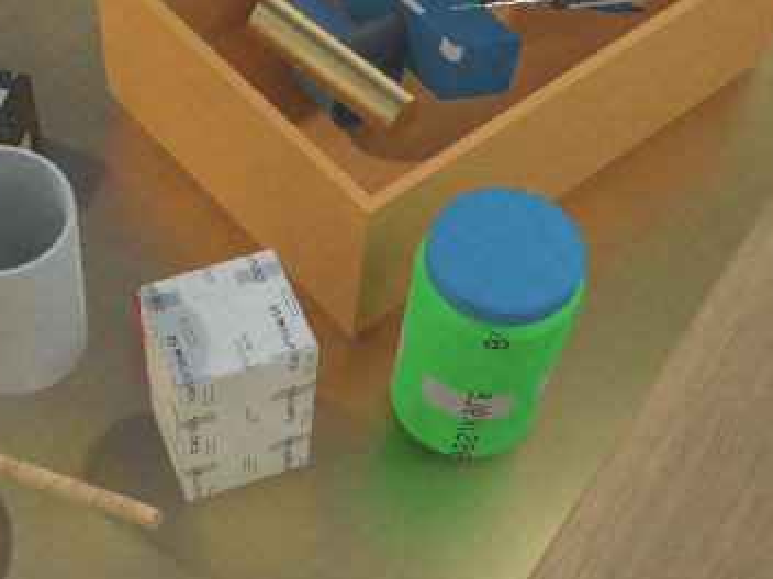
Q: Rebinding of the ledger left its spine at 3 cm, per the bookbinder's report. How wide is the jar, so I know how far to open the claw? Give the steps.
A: Distance from the camera ≈ 65.4 cm
Edge pixels: (408, 291), (559, 351)
Size in the image = √((559 - 408)² + (351 - 291)²) = 162 px
Focal length ≈ 1270 px
True size = distance from the camera × size in the image / focal length = 65.4 × 162 / 1270 = 8.3 cm
